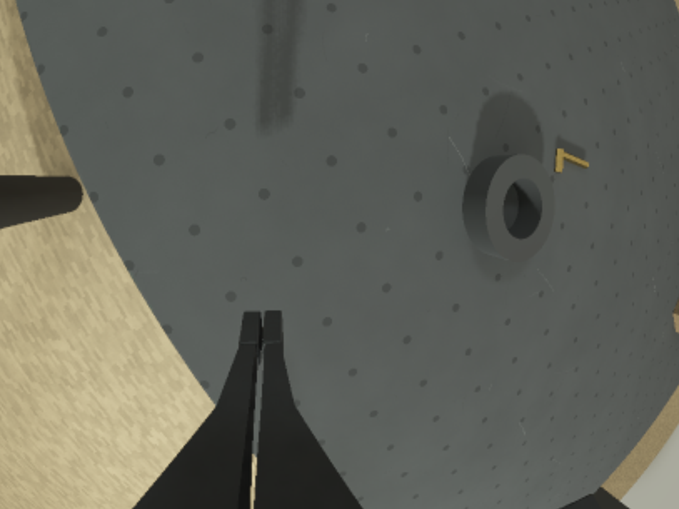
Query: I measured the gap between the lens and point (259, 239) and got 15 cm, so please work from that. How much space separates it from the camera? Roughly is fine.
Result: 15 cm.
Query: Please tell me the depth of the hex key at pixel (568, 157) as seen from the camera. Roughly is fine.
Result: Approximately 20 cm.
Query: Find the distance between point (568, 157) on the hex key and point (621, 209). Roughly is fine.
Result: Approximately 10 cm.
